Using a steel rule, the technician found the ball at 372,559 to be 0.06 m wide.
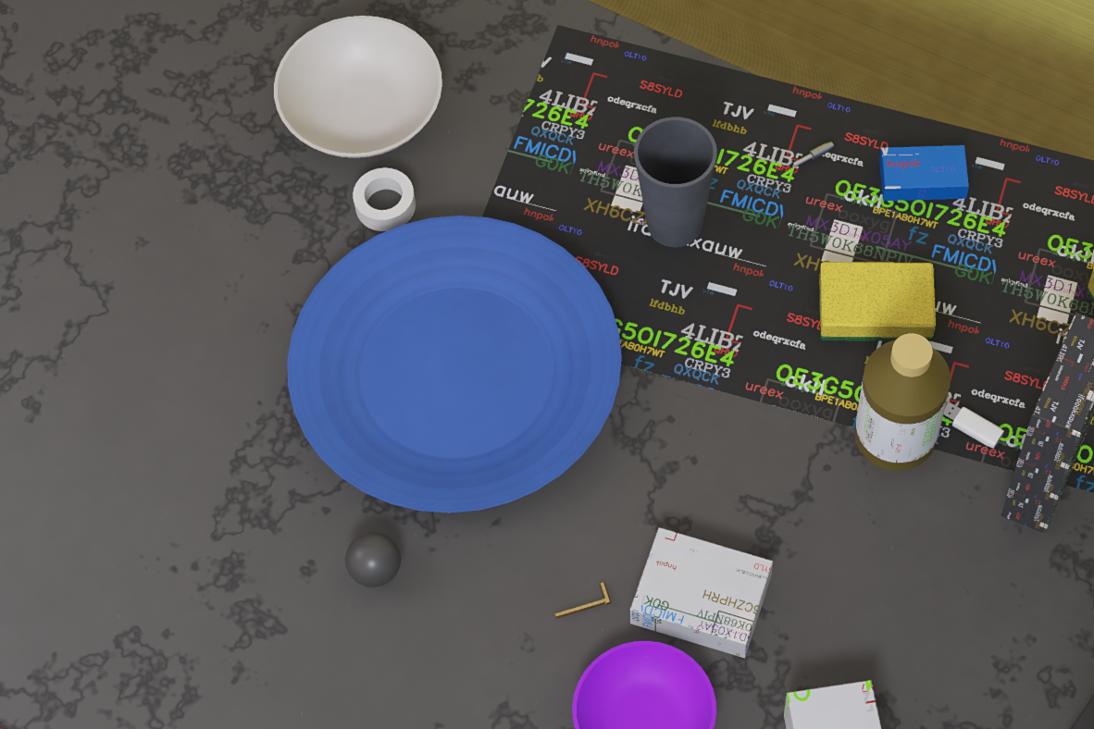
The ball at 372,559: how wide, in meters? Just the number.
0.06
